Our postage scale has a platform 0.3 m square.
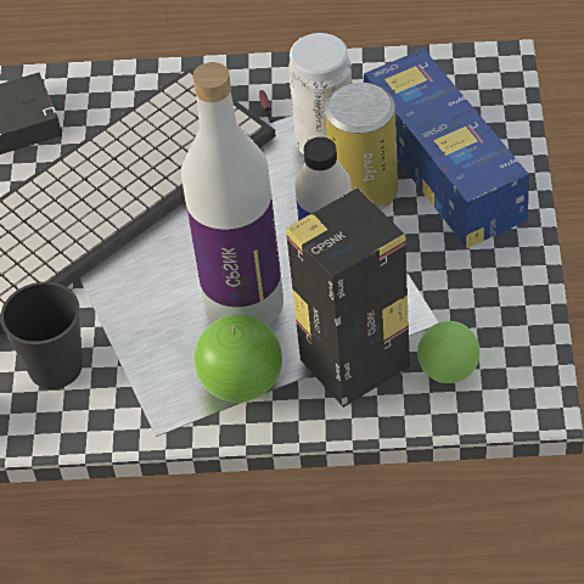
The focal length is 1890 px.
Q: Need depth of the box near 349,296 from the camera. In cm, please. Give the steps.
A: True size ≈ 10.0 cm
Endpoints: (295, 303), (406, 291)
Size in the image = √((406 − 295)² + (303 − 291)²) = 112 px
Distance from the camera = focal length × true size ÷ size in the image = 1890 × 10.0 ÷ 112 = 168.8 cm
